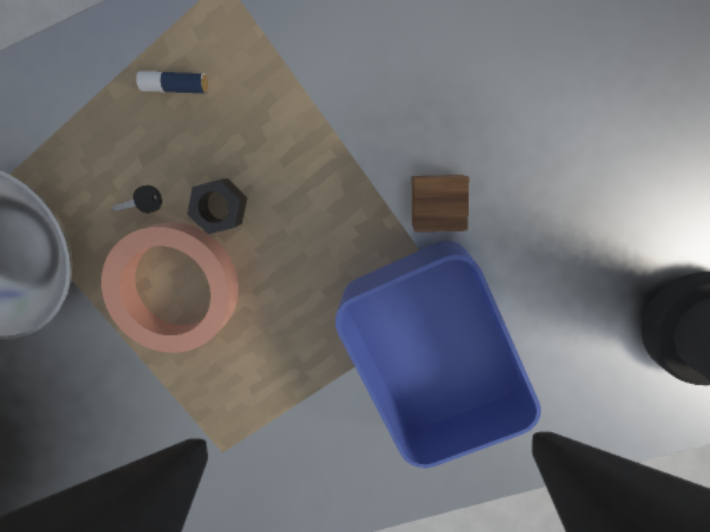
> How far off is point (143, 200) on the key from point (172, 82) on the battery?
Around 97 mm.
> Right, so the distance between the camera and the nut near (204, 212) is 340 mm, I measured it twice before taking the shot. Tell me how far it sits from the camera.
340 mm.
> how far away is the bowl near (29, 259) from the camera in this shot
Around 365 mm.
